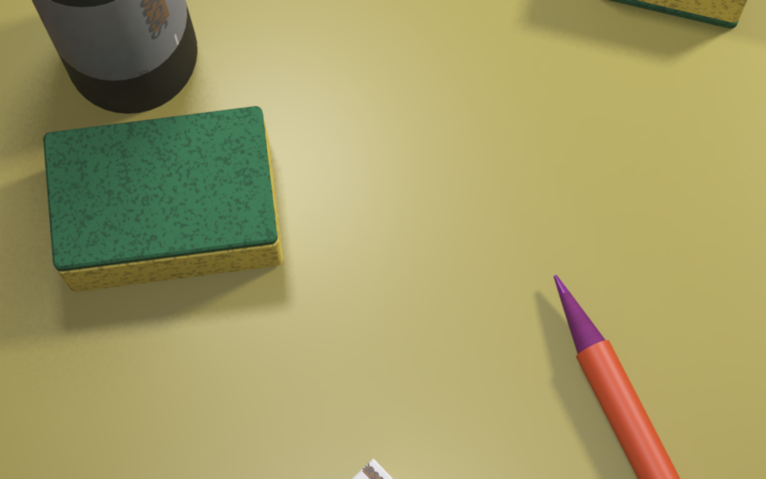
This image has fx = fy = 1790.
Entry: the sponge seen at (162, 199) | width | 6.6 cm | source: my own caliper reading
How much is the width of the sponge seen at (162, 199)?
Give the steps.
True size: about 6.6 cm (your figure)
Answer: 6.6 cm
